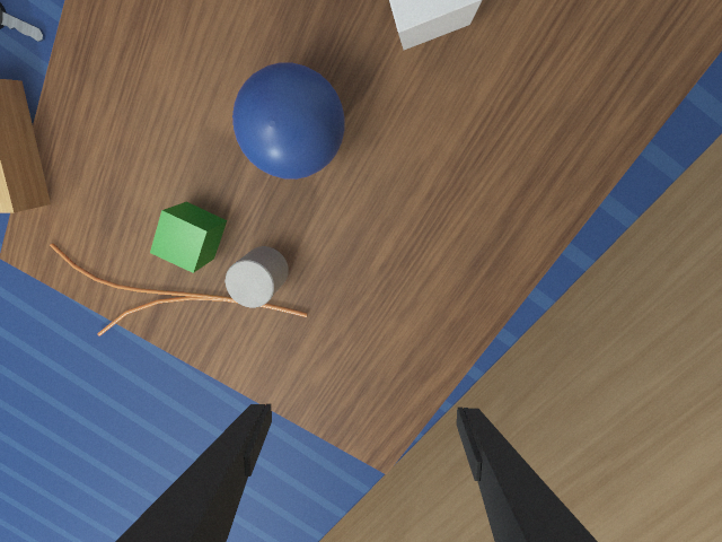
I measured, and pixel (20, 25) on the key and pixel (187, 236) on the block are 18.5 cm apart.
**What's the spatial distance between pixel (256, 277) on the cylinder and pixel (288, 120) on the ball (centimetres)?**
11.2

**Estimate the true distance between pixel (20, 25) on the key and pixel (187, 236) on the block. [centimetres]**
18.5

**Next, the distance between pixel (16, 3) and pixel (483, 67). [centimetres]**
31.8

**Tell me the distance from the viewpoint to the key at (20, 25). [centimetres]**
30.5

